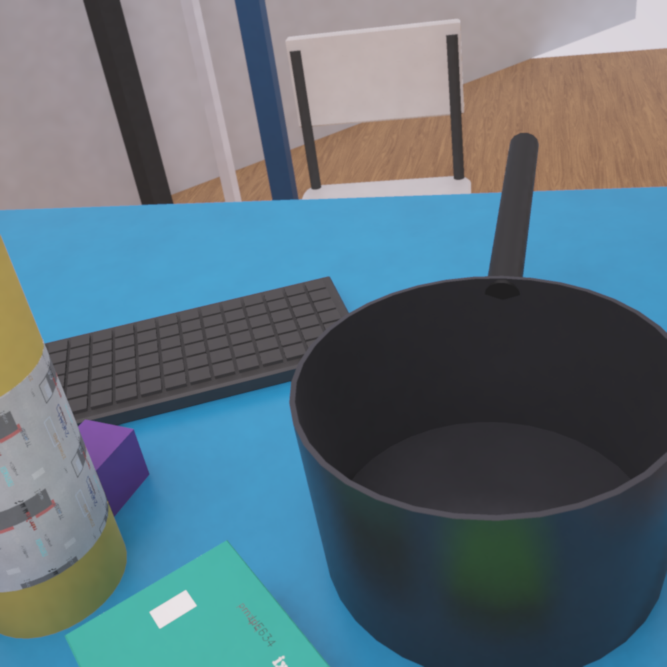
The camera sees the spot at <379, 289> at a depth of 28.2 inches.
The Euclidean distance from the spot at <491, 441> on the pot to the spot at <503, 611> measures 7.1 inches.
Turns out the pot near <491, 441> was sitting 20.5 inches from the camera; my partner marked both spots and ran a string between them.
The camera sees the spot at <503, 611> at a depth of 13.8 inches.
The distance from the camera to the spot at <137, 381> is 24.3 inches.
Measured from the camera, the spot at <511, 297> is 19 inches away.
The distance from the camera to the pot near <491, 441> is 20.5 inches.
